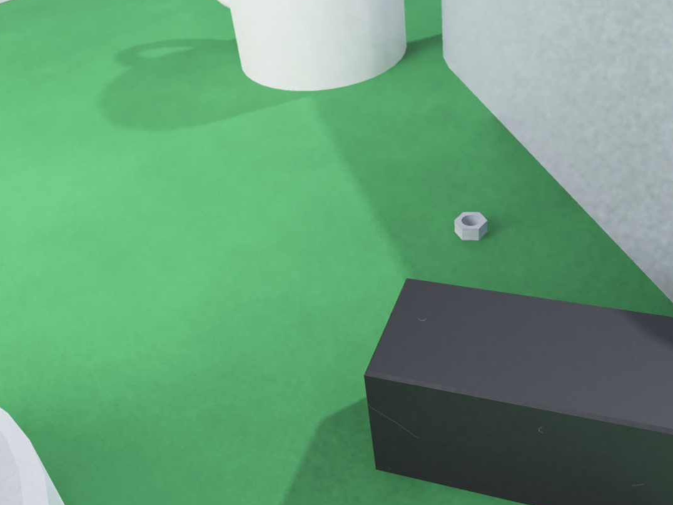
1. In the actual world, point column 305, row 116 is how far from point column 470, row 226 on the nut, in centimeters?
11.6 centimeters
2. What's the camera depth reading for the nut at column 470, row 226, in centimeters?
27 centimeters
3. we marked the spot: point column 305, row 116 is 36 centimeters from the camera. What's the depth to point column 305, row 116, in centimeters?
36 centimeters
